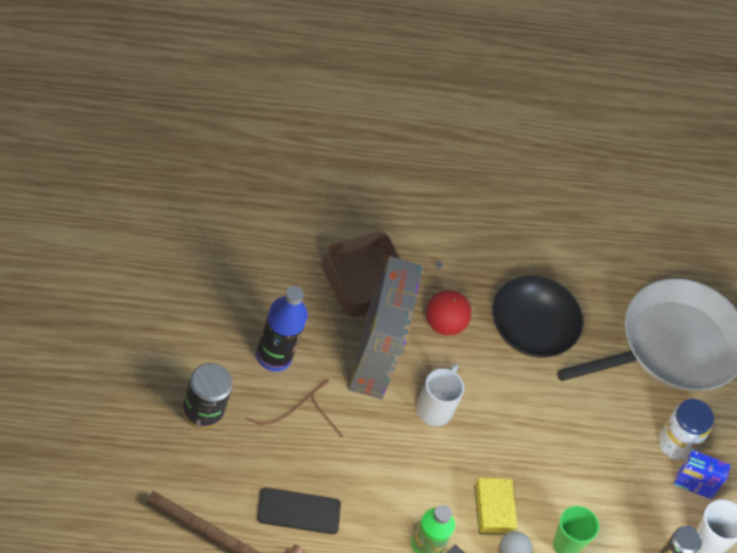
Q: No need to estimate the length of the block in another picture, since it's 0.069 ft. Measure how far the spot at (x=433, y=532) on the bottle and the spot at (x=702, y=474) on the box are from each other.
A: 1.7 ft
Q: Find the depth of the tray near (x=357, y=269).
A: 14.8 ft
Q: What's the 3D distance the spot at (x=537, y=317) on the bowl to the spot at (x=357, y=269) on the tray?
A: 1.1 ft
